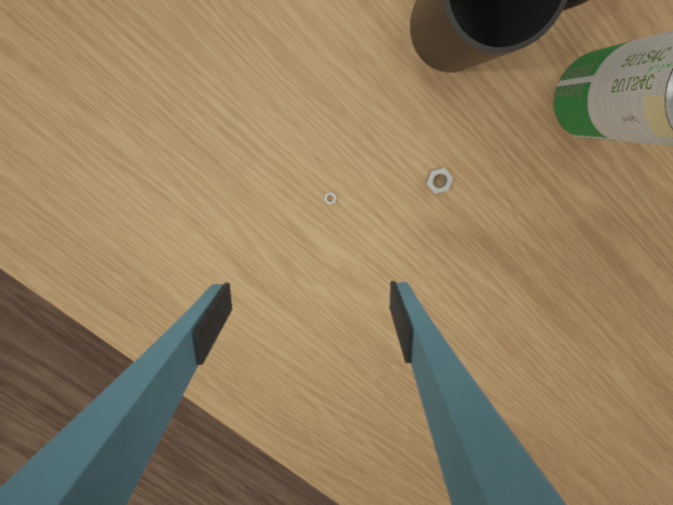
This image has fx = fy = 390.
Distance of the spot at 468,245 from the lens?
0.358 m
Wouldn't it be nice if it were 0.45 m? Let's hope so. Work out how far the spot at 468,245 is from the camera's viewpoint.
0.358 m
